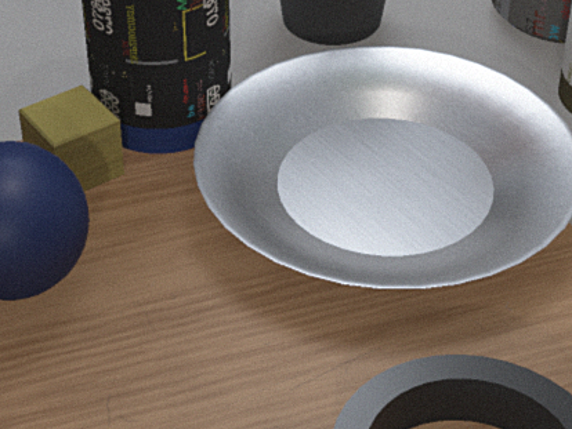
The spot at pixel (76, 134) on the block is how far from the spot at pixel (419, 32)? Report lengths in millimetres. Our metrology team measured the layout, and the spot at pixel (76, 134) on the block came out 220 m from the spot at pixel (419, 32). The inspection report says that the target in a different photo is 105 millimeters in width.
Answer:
Roughly 218 millimeters. The 220 m figure must have the wrong number or unit.
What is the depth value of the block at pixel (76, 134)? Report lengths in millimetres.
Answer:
614 millimeters
